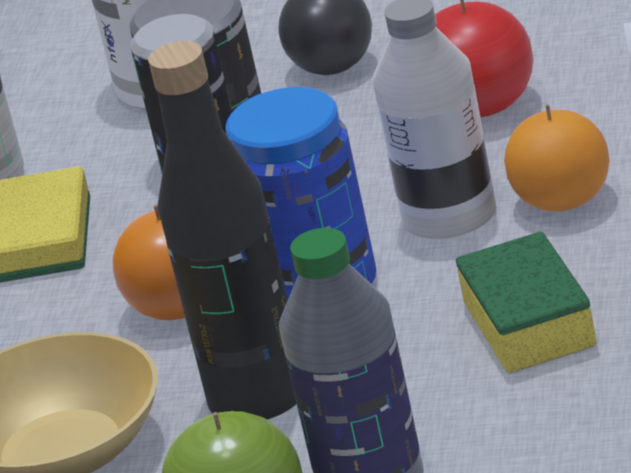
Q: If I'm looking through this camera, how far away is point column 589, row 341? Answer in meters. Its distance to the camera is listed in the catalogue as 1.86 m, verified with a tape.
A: 1.86 m.
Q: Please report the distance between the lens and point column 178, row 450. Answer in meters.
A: 1.74 m.
